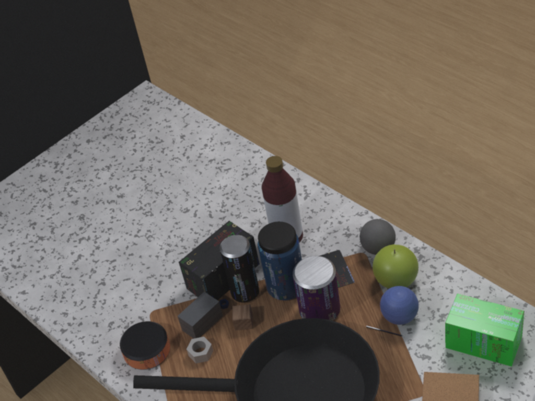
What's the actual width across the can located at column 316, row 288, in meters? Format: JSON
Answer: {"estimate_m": 0.07}
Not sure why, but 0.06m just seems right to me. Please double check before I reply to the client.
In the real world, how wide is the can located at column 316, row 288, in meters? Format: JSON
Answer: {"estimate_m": 0.07}
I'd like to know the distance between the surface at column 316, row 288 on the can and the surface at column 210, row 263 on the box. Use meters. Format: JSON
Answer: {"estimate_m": 0.22}
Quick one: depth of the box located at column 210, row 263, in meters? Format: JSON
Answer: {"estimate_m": 1.79}
